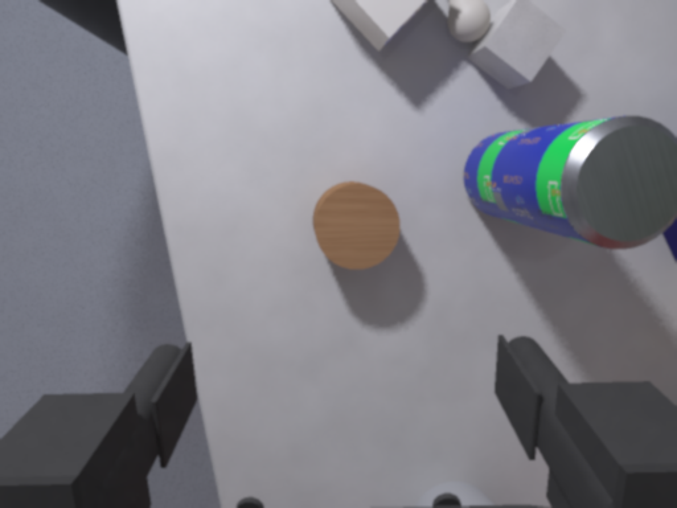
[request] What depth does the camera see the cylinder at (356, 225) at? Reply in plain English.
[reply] Estimated at 30.2 cm.
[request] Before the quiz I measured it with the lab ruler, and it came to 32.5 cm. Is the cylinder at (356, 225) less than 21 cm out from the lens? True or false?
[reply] False
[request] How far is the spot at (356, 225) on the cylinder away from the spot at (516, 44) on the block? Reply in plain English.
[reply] It comes to 14.3 cm.
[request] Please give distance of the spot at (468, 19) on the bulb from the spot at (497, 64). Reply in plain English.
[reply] 3.2 cm
